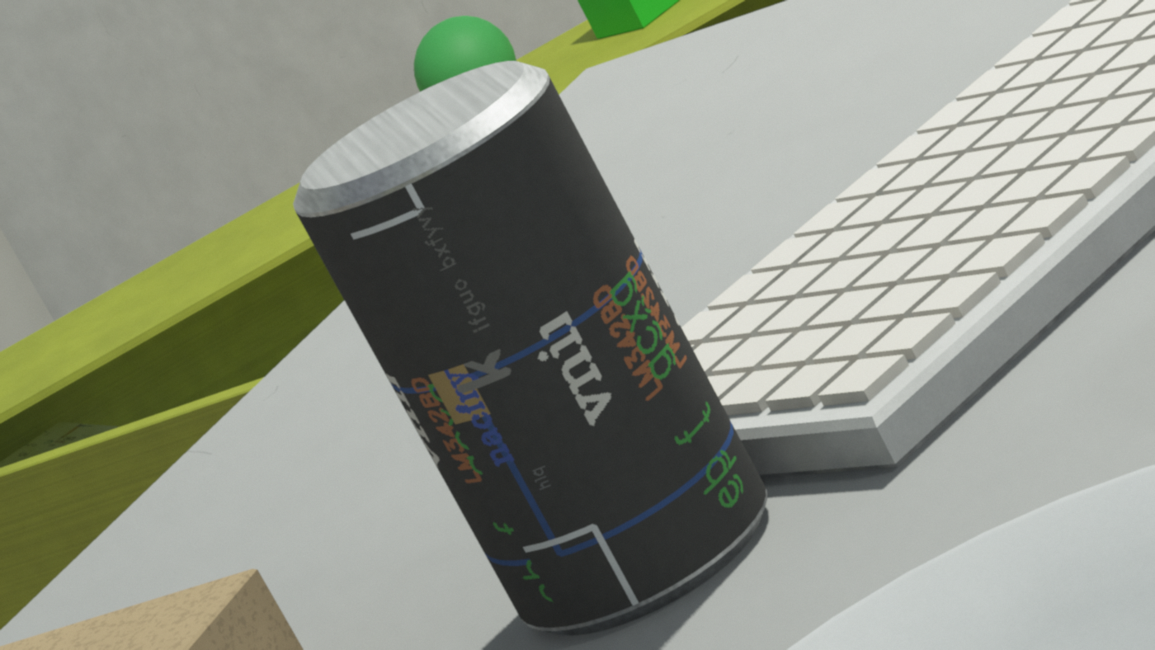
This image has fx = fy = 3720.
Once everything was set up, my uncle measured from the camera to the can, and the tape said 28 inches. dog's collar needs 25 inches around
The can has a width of 2.2 inches.
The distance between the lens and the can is 28 inches.
